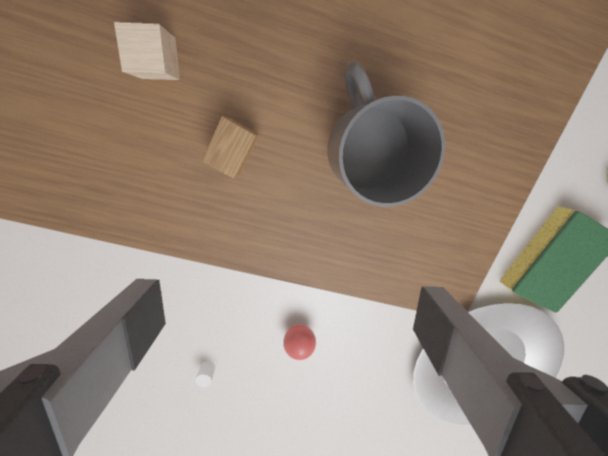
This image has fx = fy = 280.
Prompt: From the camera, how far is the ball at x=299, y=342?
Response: ~34cm.

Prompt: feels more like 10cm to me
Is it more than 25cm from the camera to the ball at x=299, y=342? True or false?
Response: True.

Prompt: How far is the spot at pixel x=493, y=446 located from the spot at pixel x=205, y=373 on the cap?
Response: ~37cm.

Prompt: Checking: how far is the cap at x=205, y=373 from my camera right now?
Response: ~37cm.

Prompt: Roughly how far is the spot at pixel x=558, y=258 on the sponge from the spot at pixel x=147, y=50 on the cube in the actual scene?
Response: ~48cm.

